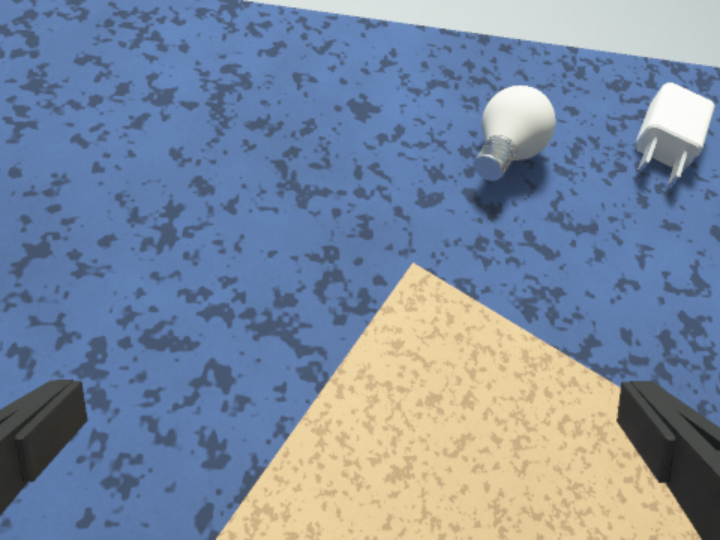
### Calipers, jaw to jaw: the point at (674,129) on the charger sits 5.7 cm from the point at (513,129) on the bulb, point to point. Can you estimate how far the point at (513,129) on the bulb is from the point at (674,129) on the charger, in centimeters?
5.7 cm.

